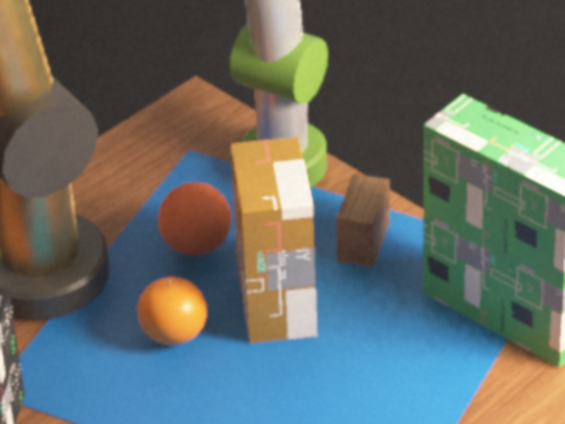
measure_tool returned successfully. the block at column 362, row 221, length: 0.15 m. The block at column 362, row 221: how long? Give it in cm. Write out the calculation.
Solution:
Real span = 15.0 cm (as stated)
No estimate is needed, so the answer is 15.0 cm.
